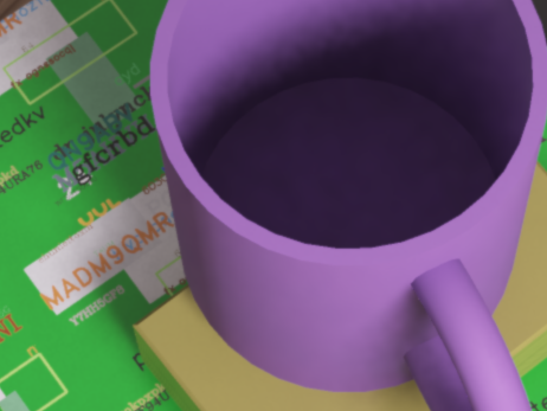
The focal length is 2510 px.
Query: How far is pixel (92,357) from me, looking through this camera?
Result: Approx. 21.2 in
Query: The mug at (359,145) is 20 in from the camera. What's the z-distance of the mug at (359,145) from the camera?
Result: 20 in
